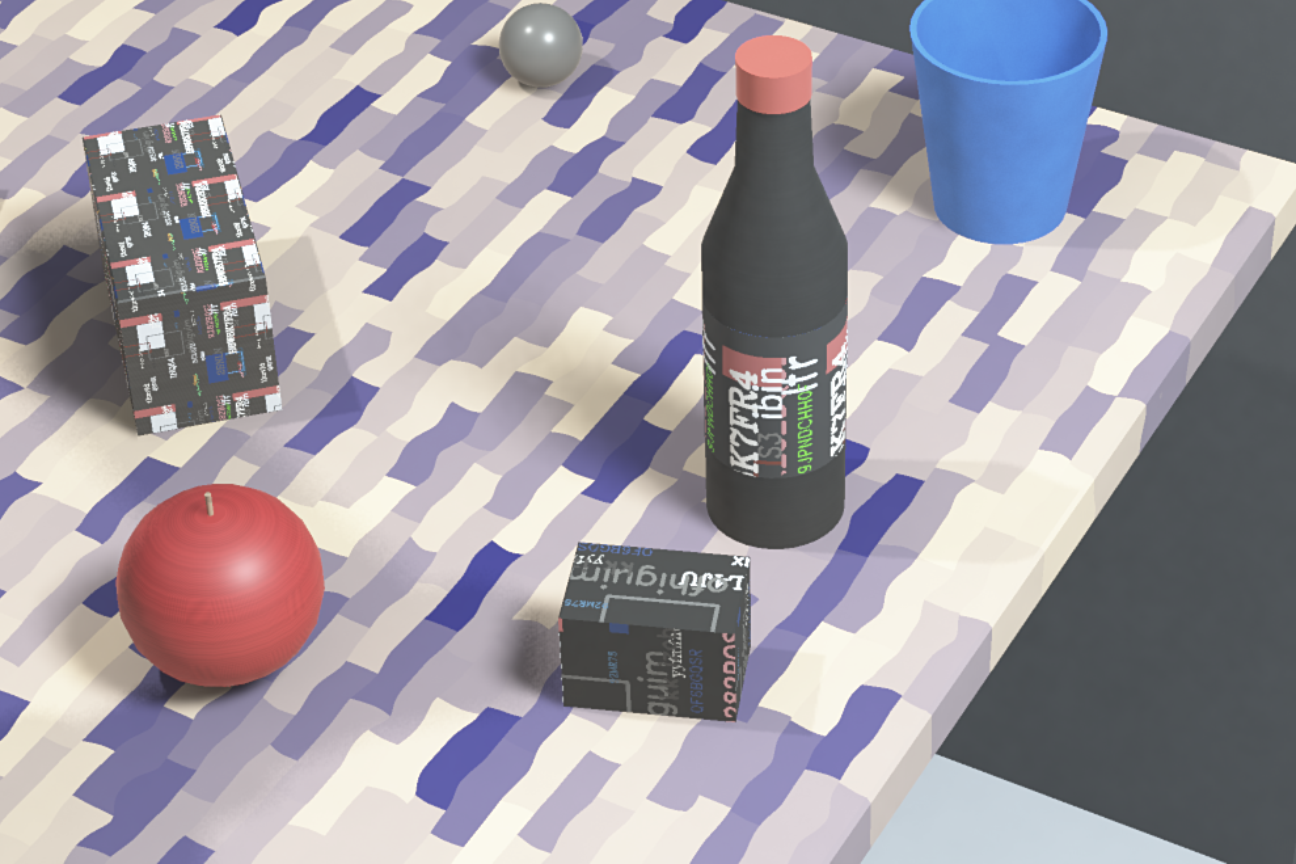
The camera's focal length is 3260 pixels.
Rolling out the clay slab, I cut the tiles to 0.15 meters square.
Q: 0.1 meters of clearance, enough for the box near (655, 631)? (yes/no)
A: Yes
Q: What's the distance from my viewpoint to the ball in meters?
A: Approximately 1.64 meters
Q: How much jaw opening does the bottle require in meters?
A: Approximately 0.06 meters
